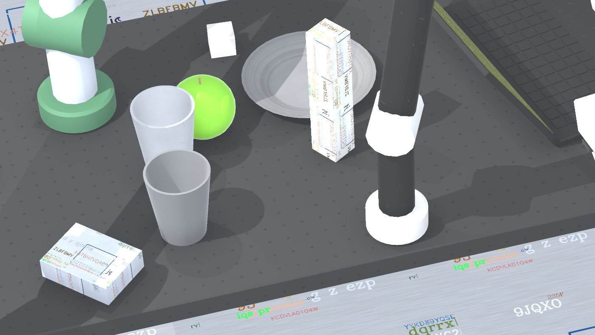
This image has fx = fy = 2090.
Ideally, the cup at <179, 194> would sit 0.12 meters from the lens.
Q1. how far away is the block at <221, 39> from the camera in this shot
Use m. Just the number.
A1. 2.73

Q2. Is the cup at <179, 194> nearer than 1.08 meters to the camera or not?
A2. no

